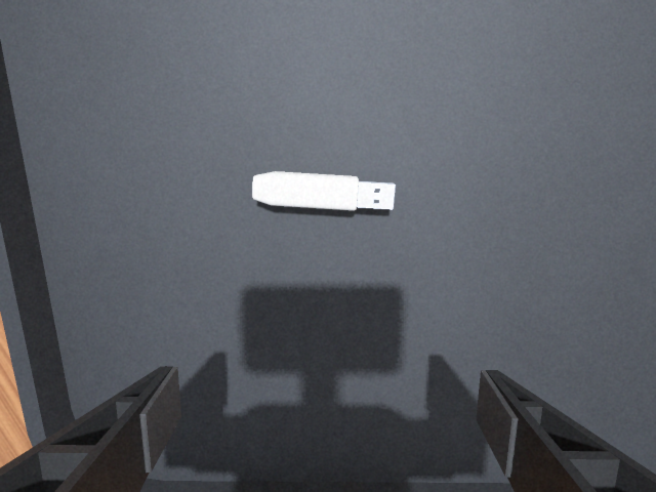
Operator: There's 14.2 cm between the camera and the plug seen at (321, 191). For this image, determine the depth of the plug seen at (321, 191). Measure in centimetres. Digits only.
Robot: 14.2
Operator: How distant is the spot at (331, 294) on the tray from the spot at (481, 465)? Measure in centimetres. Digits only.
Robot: 9.3
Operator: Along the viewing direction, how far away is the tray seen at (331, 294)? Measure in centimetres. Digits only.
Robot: 16.2
